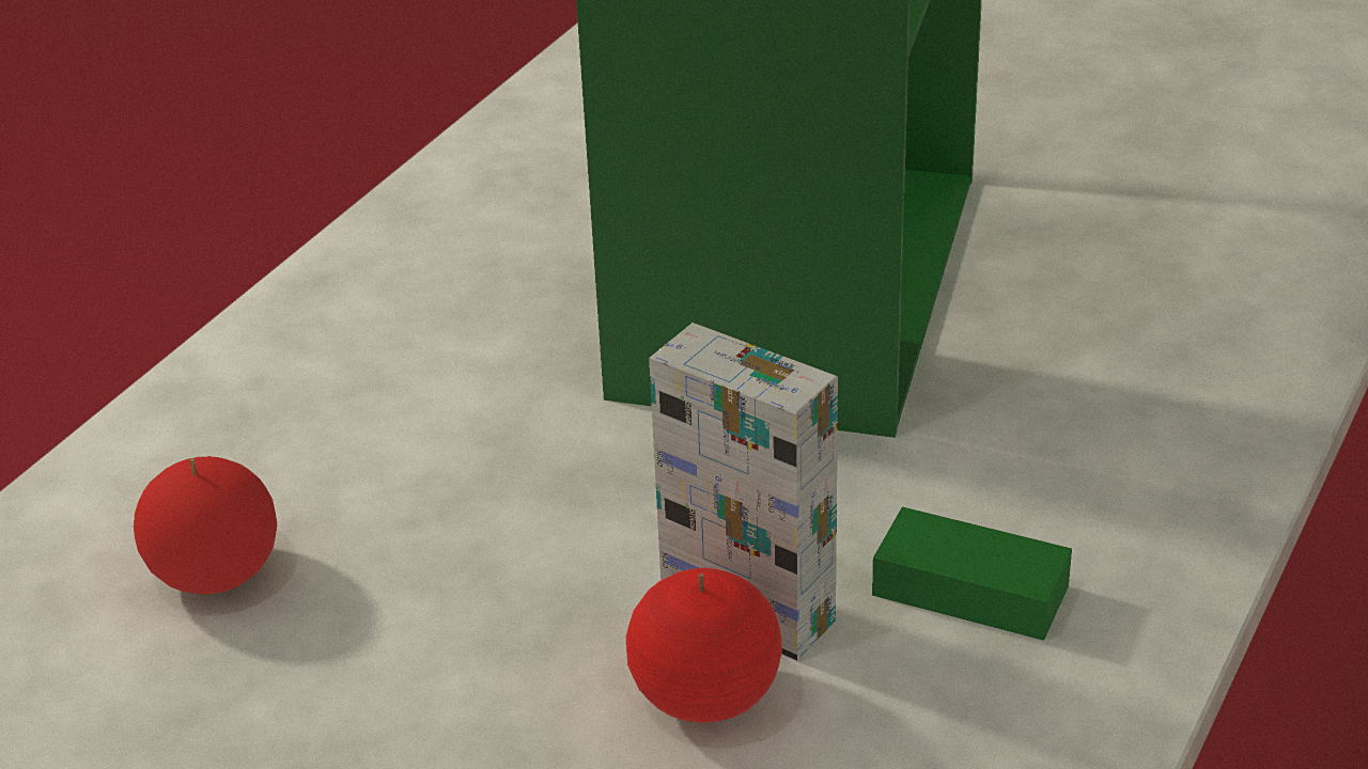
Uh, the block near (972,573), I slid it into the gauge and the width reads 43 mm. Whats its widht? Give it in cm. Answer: 4.3 cm
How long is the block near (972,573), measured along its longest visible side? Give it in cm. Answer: 8.3 cm
